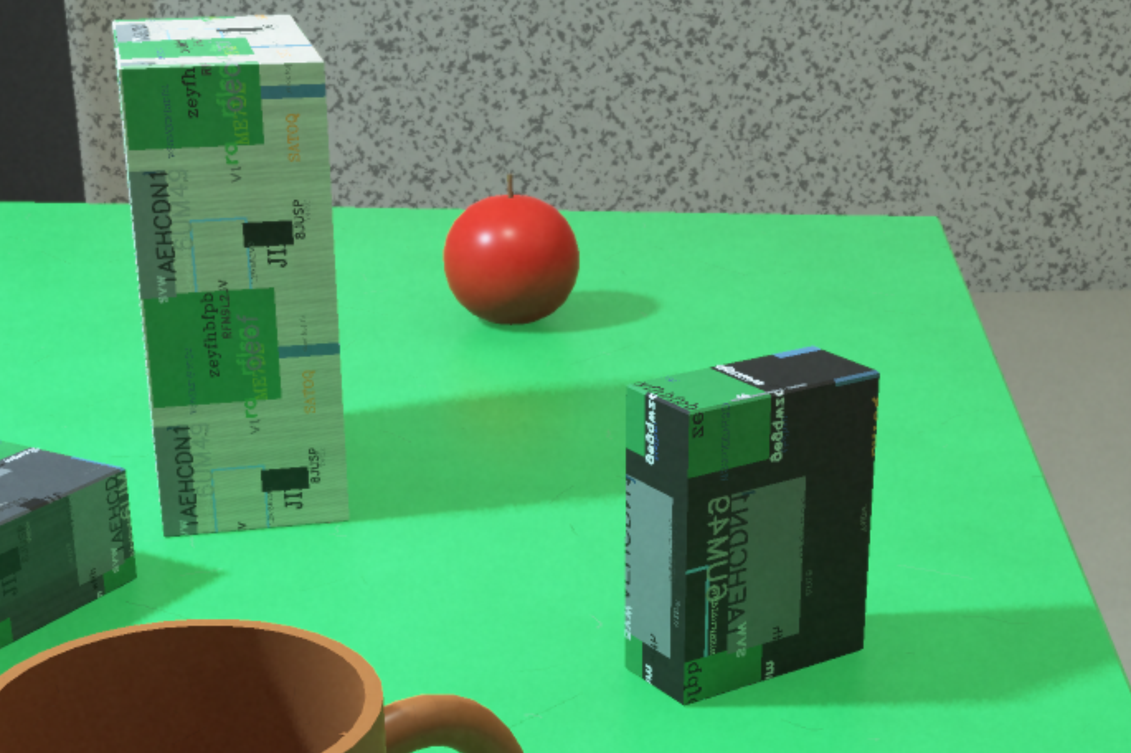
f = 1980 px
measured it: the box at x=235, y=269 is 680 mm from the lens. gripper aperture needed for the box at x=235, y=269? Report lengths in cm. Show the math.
Distance from the camera ≈ 68.0 cm (from the question)
Endpoints: (138, 279), (334, 261)
Size in the image = √((334 - 138)² + (279 - 261)²) = 197 px
True size = distance from the camera × size in the image / focal length = 68.0 × 197 / 1980 = 6.8 cm
